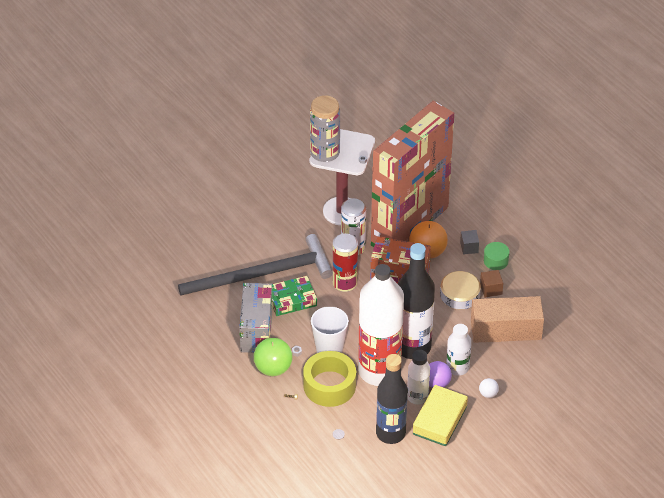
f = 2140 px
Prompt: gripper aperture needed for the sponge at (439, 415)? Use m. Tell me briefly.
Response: Measured across, the sponge at (439, 415) comes to 0.08 m.

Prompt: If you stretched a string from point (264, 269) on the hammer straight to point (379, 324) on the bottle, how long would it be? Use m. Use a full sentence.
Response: The direct distance between point (264, 269) on the hammer and point (379, 324) on the bottle works out to 0.42 m.

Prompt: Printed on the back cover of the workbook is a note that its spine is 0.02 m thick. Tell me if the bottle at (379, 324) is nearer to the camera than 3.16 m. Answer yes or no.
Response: no

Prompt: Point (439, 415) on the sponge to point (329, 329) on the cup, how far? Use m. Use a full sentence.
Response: The distance from point (439, 415) on the sponge to point (329, 329) on the cup is 0.31 m.

